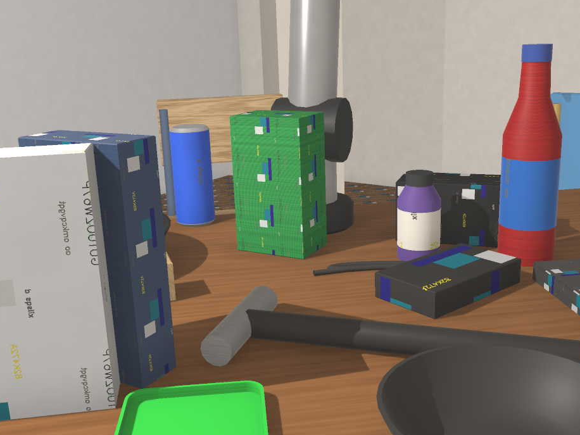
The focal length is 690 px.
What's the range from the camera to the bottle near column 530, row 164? 71.2 centimeters
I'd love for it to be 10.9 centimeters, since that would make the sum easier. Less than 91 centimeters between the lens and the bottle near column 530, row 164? yes
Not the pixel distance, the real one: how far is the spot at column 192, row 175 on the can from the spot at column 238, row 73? 441.1 centimeters
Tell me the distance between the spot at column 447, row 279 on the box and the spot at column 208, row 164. 40.6 centimeters
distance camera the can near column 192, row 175 91.8 centimeters
